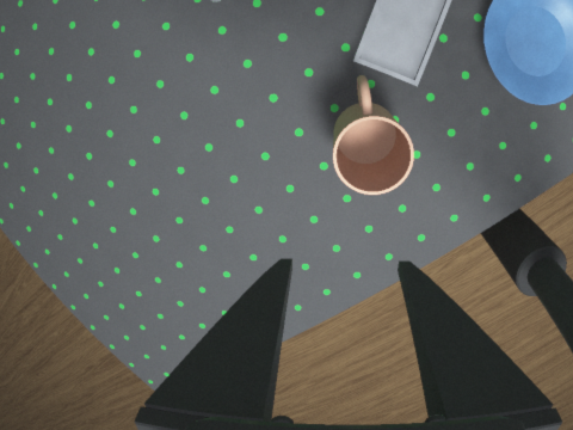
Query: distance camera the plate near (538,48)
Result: 38 centimeters.
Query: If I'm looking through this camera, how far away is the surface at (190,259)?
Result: 56.4 centimeters.
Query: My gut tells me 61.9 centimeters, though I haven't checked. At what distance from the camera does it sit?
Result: 56.4 centimeters.
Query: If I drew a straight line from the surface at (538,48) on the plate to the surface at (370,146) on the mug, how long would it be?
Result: 25.5 centimeters.
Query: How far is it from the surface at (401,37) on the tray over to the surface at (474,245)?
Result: 105.2 centimeters.
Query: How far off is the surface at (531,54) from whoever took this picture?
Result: 38.4 centimeters.
